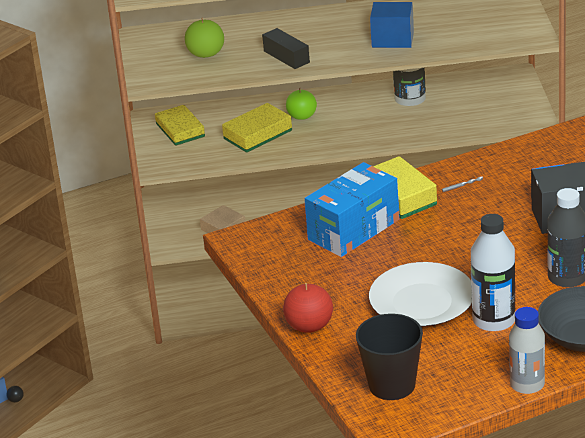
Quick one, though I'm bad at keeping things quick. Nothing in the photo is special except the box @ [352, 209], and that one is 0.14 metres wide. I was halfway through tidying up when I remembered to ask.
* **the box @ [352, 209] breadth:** 0.14 metres
